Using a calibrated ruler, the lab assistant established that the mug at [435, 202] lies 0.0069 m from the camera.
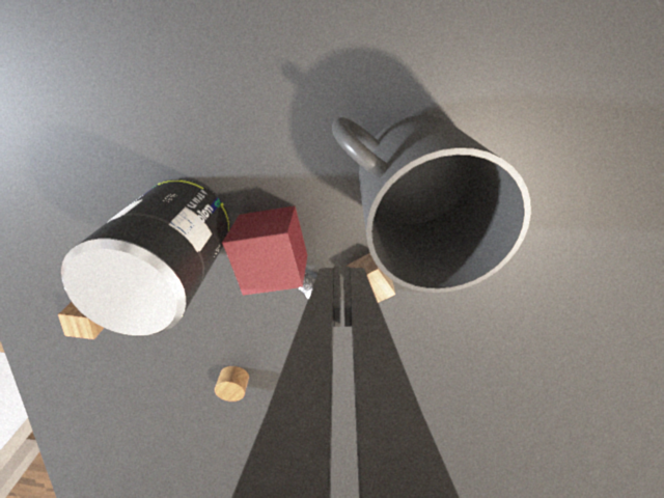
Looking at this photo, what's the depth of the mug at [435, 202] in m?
That 0.0069 m doesn't fit this picture. I'd estimate 0.287 m.
